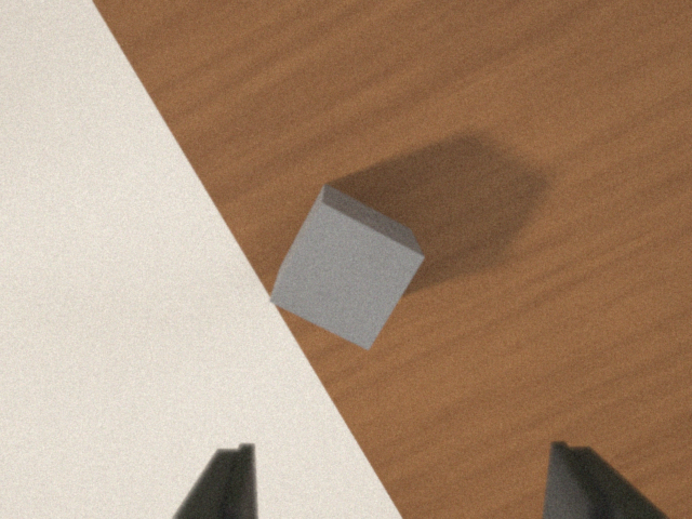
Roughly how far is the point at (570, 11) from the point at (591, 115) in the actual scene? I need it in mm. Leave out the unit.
35
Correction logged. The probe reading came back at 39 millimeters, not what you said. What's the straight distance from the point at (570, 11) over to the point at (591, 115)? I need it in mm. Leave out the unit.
39
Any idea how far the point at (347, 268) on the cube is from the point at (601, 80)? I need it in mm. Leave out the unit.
121
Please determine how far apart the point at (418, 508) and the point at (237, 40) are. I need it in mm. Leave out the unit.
221
